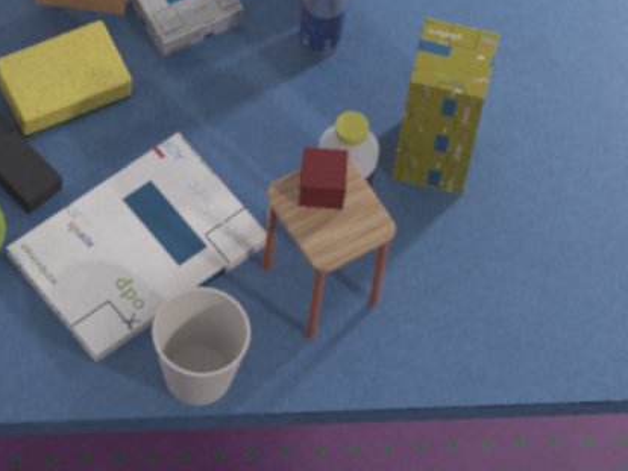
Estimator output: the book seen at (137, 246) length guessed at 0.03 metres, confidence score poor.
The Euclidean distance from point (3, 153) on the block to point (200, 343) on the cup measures 0.27 metres.
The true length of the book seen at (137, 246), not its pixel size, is 0.21 metres.
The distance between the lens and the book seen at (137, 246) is 2.97 metres.
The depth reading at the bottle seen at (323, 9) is 3 metres.
